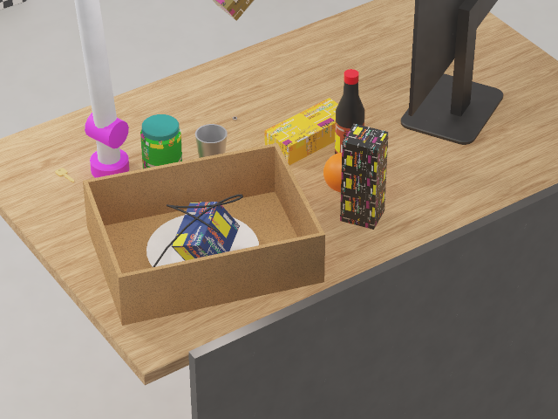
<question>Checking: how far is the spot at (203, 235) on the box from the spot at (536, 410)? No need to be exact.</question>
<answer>0.8 m</answer>
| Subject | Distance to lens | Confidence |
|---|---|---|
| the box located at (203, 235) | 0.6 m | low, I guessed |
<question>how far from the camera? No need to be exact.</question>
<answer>3.2 m</answer>
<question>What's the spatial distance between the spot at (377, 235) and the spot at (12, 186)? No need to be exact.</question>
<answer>0.8 m</answer>
